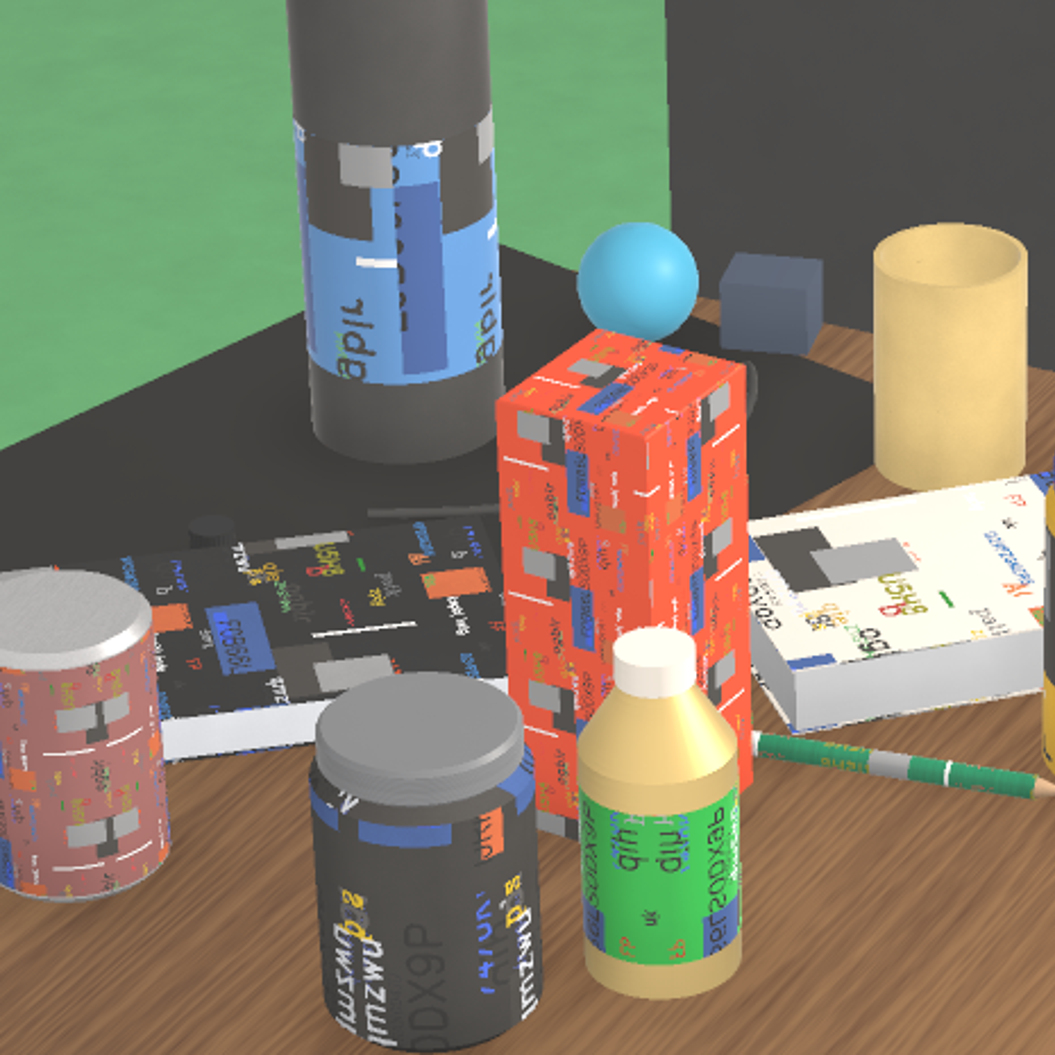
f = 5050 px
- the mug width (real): 0.07 metres
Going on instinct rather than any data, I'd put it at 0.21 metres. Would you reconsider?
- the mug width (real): 0.07 metres
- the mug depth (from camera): 2.2 metres
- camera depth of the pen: 2.01 metres
